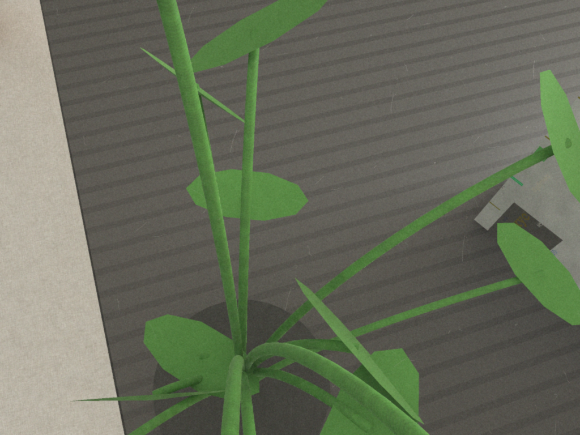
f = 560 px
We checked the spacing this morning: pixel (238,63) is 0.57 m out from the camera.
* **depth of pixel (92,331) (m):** 1.145
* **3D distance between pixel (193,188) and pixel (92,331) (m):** 0.925
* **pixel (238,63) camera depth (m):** 0.57
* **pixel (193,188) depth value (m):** 0.325
